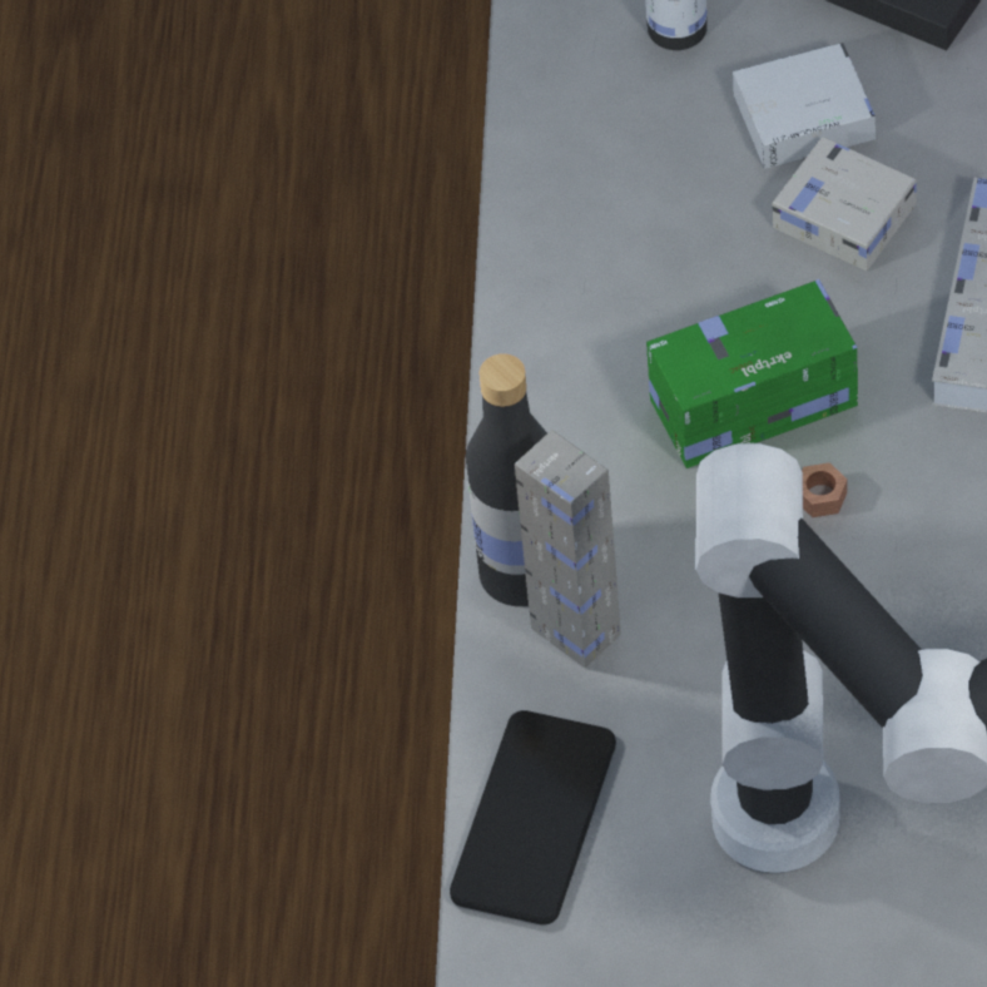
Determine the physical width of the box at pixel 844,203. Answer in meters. 0.08
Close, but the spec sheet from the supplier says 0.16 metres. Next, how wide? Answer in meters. 0.16
